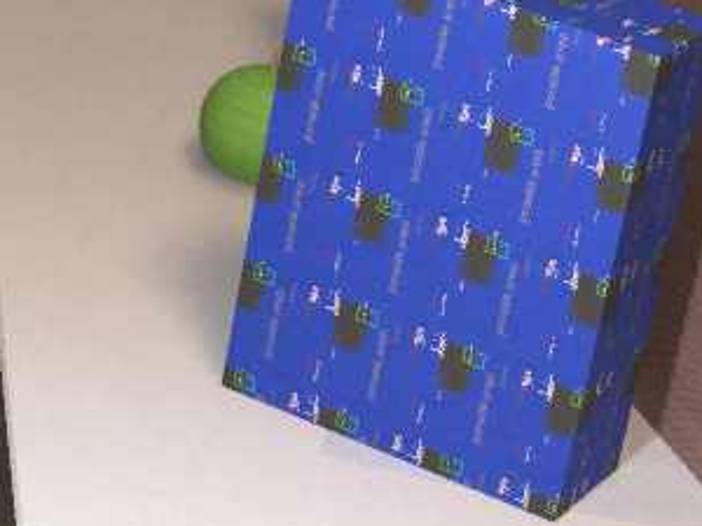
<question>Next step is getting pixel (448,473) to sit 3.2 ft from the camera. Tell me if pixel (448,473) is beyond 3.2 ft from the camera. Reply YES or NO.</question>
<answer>YES.</answer>
